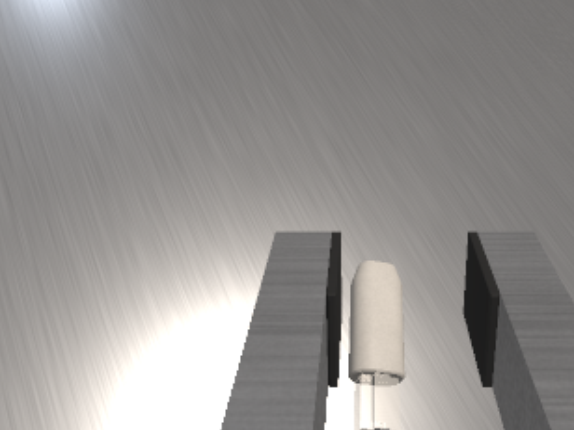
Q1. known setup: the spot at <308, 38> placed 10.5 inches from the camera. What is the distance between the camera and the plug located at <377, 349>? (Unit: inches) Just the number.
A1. 7.3

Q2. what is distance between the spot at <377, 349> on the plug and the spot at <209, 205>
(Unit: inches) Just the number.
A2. 2.9

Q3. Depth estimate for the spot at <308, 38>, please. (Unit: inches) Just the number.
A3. 10.5

